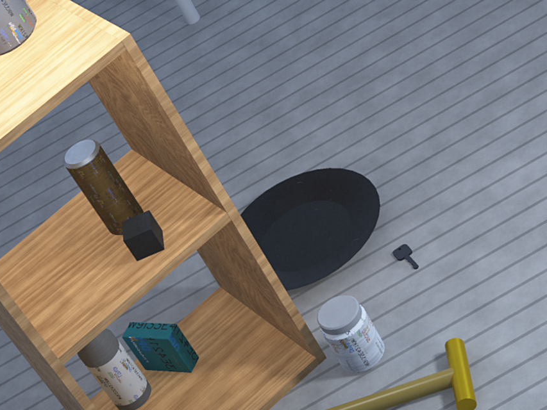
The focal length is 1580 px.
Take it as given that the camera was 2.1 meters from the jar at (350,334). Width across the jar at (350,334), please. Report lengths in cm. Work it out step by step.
Distance from the camera ≈ 210.0 cm (as stated)
Edge pixels: (329, 345), (371, 321)
Size in the image = √((371 - 329)² + (345 - 321)²) = 48 px
Physical size = distance from the camera × size in the image / focal length = 210.0 × 48 / 1580 = 6.4 cm
